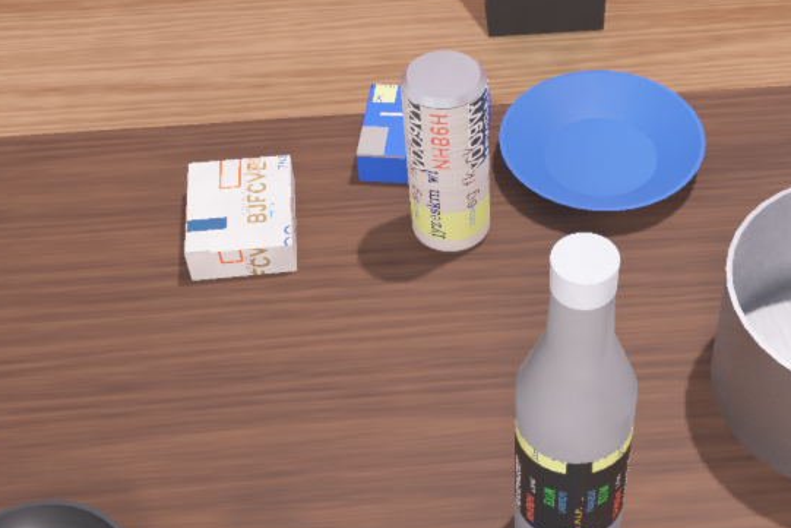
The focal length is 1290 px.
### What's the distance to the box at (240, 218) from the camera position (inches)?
33.8 inches

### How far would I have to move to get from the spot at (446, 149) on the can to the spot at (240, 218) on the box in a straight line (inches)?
6.2 inches

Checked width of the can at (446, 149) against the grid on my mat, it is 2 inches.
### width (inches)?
2 inches

